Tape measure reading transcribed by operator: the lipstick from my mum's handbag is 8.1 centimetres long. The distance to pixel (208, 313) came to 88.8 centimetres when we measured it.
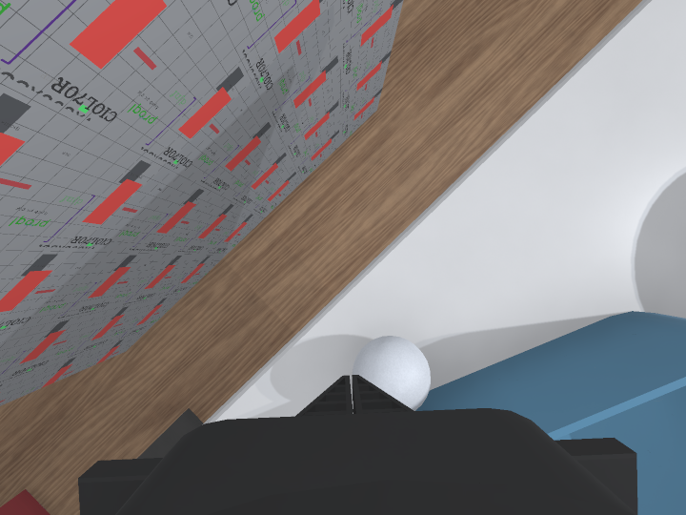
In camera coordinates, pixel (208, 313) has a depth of 88.8 centimetres.
